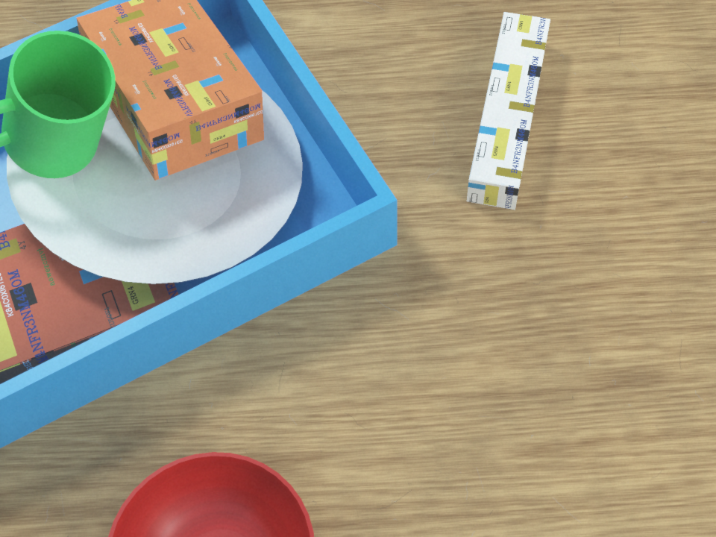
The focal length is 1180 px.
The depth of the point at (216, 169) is 1010 mm.
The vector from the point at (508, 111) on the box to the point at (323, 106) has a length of 161 mm.
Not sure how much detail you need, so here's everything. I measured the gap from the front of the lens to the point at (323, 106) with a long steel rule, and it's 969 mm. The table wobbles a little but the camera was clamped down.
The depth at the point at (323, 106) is 969 mm.
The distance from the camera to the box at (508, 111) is 1006 mm.
